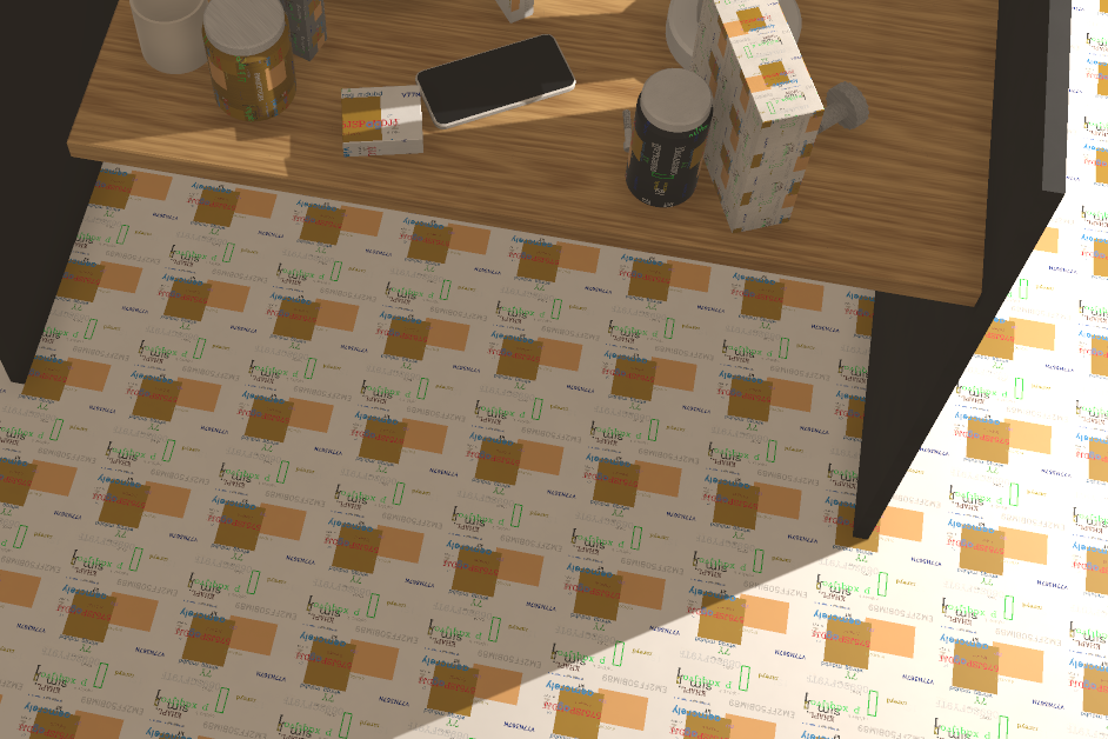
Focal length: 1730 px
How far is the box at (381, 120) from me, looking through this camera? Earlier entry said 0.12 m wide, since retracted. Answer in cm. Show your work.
Physical span ≈ 8.1 cm
Endpoints: (342, 122), (421, 118)
Span in the image = sqrt((421 - 342)^2 + (122 - 118)^2) = 79 px
Depth = focal length * physical span / span in the image = 1730 * 8.1 / 79 = 177.4 cm
